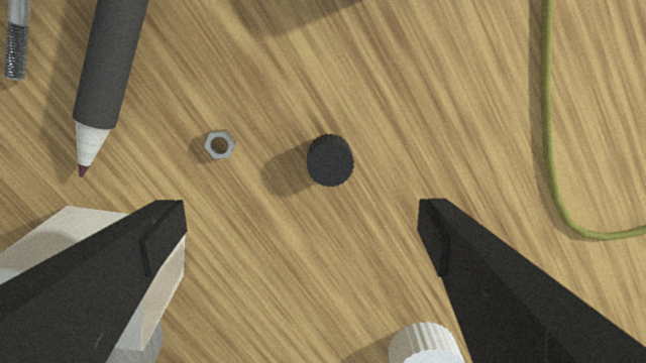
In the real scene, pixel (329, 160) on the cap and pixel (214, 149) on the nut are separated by 5.8 centimetres, point to point.
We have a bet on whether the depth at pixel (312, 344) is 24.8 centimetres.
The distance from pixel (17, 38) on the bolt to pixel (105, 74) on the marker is 4.2 centimetres.
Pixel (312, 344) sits 24.7 centimetres from the camera.
